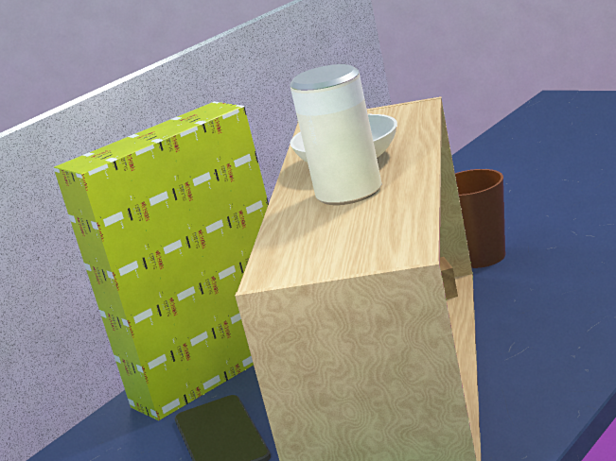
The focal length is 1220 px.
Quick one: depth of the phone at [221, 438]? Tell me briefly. Around 49.9 inches.
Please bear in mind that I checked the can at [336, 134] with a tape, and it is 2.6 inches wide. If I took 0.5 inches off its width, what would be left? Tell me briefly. Going by the figure you gave, it's 2.1 inches.
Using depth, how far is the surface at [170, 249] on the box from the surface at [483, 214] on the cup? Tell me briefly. I get 16.2 inches.
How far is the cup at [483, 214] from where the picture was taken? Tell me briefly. 60.8 inches.
